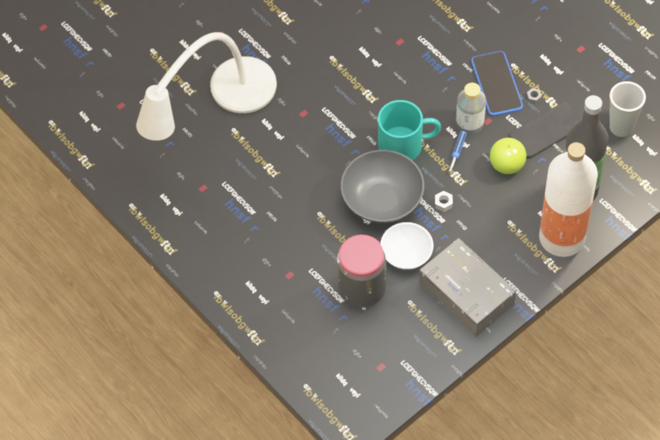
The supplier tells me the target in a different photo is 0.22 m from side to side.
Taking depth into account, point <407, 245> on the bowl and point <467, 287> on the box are 0.17 m apart.
